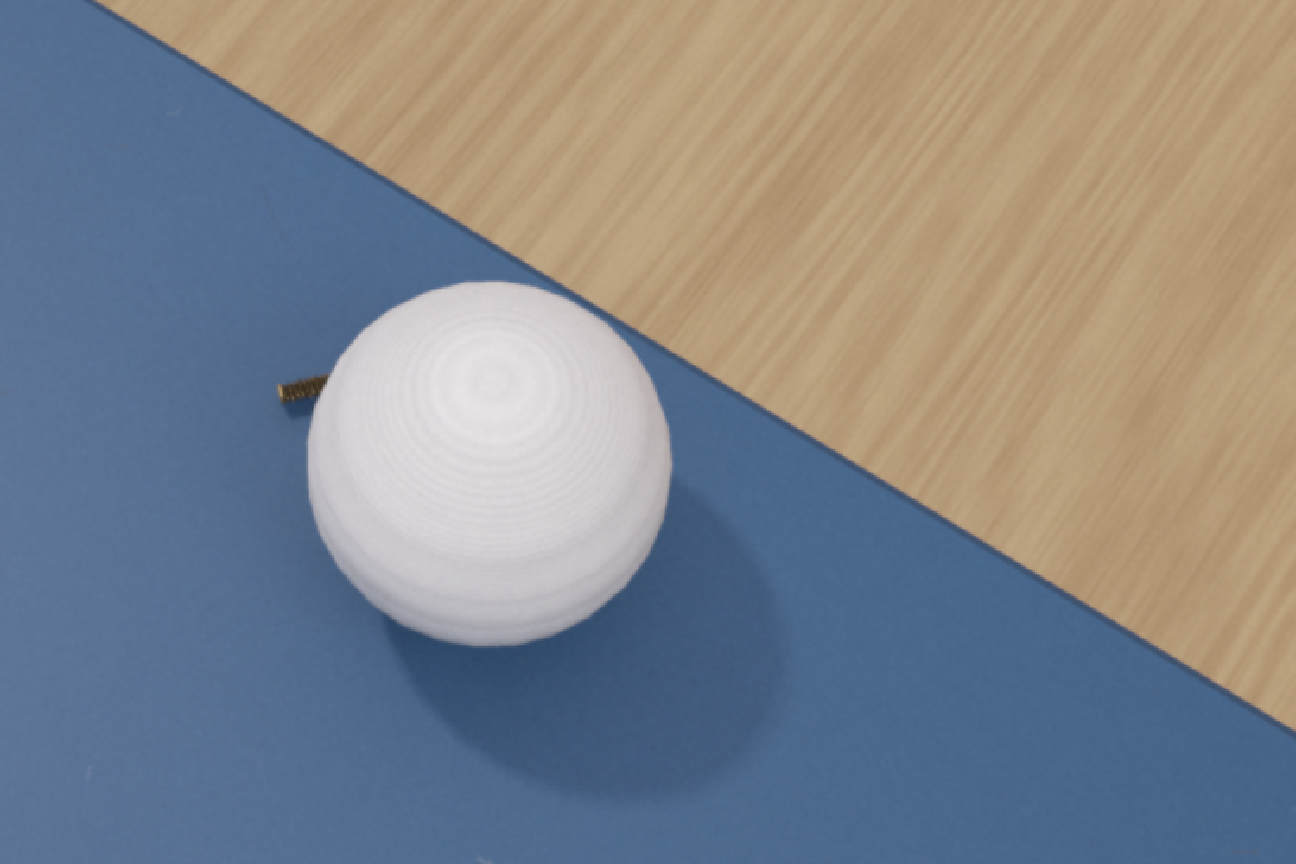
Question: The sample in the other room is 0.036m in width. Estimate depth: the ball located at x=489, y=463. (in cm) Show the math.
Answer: Actual size ≈ 4.2 cm
Endpoints: (308, 463), (671, 463)
Size in pixels = 671 - 308 = 363 px
Focal length ≈ 2740 px
Depth = focal length · actual size / size in pixels = 2740 · 4.2 / 363 = 31.7 cm
